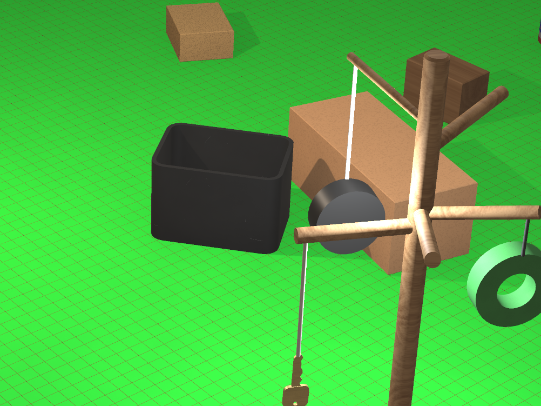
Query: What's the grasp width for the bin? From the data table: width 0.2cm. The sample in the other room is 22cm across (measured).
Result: 0.2cm can't be right. It looks like about 15cm.
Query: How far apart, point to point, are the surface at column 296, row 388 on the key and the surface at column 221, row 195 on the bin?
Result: approx. 38cm
